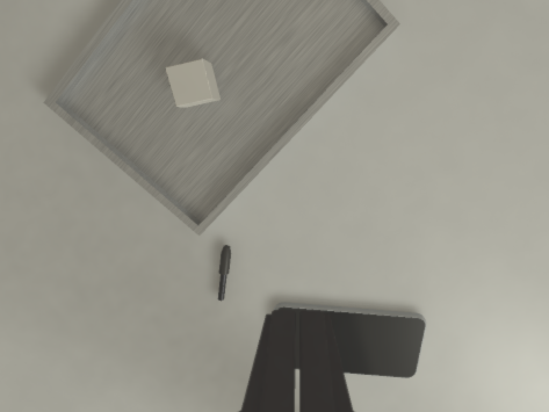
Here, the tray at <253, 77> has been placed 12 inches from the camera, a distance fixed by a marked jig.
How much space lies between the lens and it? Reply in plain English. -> You said it's 12 inches.
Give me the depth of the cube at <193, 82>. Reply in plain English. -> 11.1 inches from the camera.
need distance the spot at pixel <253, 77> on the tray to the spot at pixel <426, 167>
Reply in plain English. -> Straight line: 6.8 inches.
